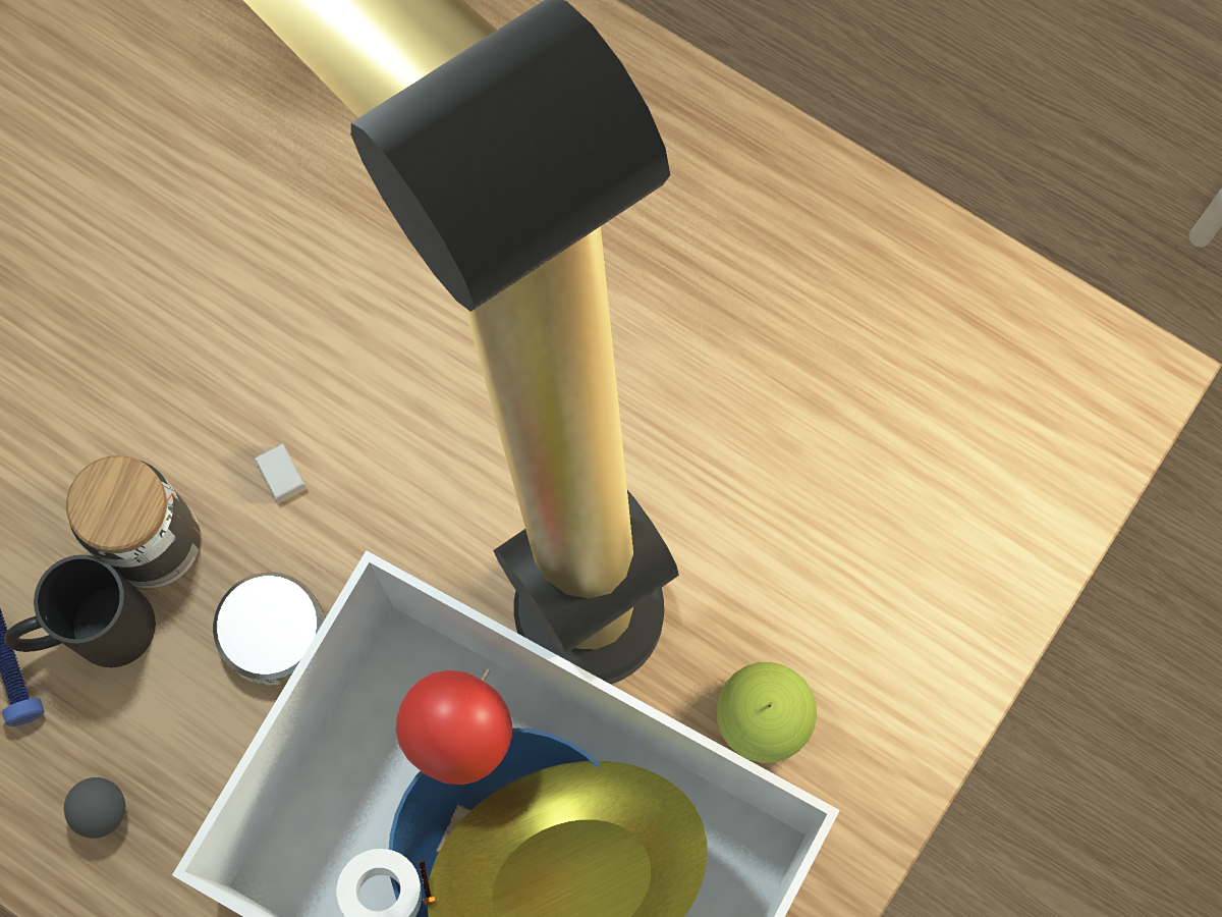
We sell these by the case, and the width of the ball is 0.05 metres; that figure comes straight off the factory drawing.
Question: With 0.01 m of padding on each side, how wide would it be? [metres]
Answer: 0.07 m

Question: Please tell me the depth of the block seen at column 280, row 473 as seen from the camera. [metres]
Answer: 1.85 m

